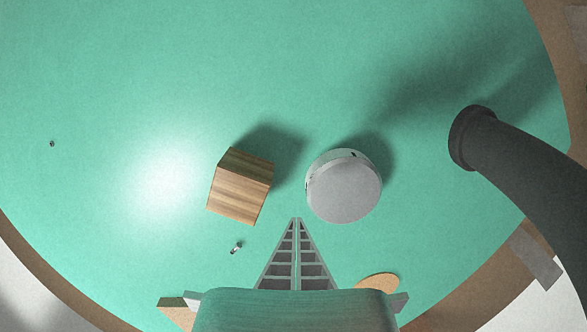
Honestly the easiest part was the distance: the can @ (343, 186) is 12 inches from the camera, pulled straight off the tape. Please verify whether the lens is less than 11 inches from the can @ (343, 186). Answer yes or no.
no
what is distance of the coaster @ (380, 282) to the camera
~17.9 inches
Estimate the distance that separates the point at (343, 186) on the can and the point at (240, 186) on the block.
~5.3 inches
